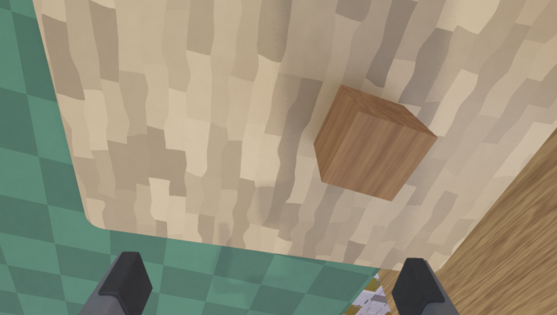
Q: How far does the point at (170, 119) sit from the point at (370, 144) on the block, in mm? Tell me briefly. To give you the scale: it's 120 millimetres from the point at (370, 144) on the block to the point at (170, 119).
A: 120 millimetres
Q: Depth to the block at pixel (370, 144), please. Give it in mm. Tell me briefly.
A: 129 millimetres from the camera.
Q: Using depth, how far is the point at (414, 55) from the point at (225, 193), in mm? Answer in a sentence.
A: It comes to 150 millimetres.
